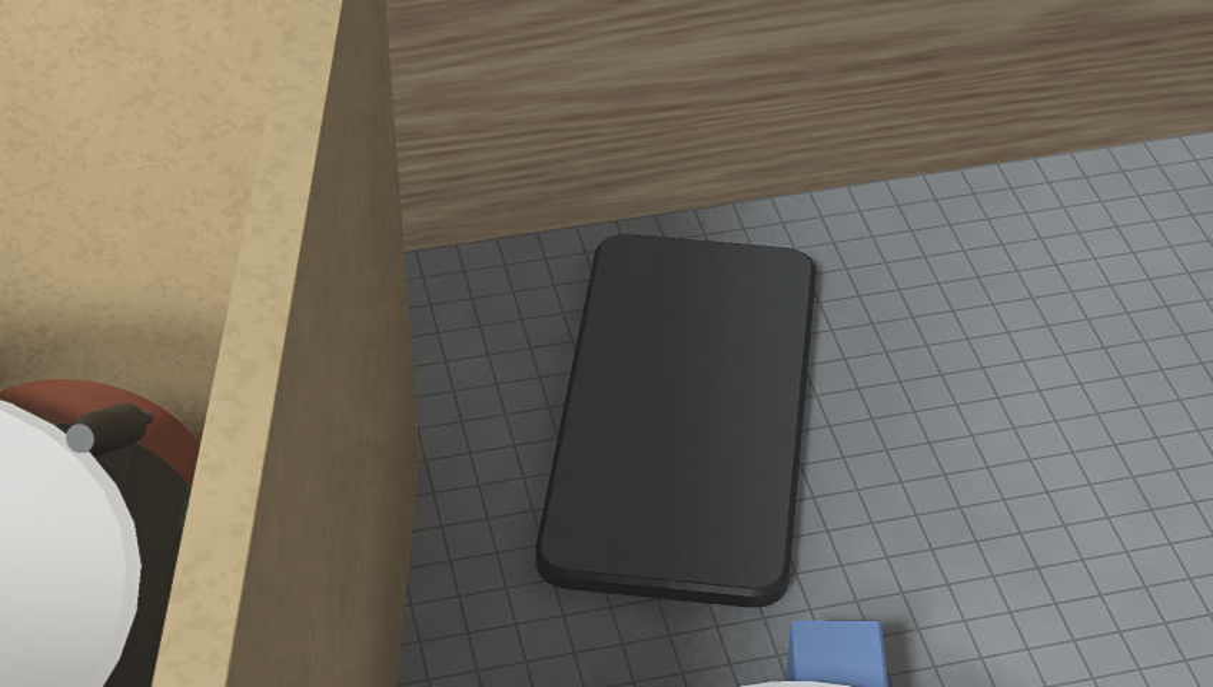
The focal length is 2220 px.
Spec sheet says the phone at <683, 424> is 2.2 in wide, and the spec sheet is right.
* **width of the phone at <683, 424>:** 2.2 in
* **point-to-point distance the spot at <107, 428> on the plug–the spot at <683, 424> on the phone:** 7 in
